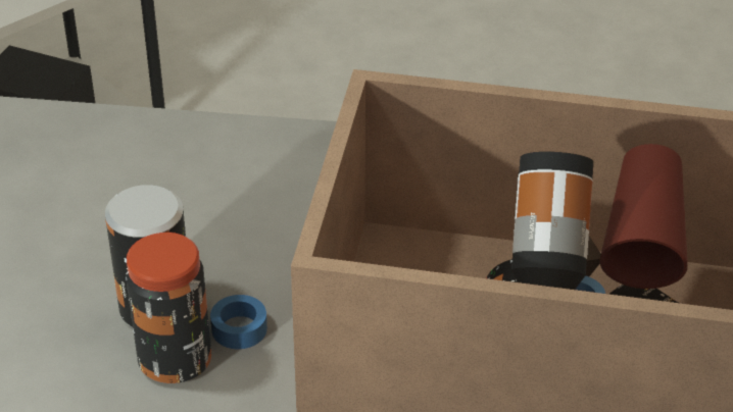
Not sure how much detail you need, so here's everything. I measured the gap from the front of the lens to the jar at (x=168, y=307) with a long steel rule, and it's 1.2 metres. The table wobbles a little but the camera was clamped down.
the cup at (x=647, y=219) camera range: 1.206 metres
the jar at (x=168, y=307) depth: 1.2 metres
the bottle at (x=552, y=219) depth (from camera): 1.174 metres
